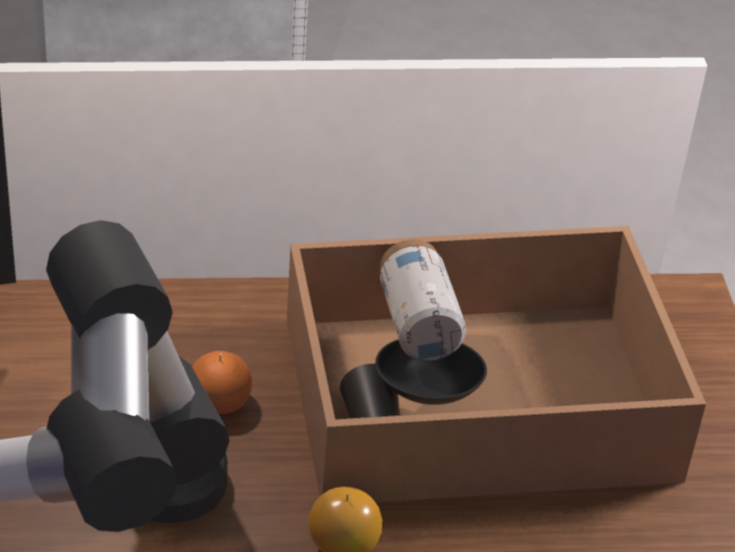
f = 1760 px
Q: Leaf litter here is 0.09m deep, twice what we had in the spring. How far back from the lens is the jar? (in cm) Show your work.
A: Real span ≈ 7.2 cm
Edges: (389, 310), (452, 289)
Span in the image = √((452 − 389)² + (310 − 289)²) = 66 px
Distance = focal length × real span ÷ span in the image = 1760 × 7.2 ÷ 66 = 192.0 cm
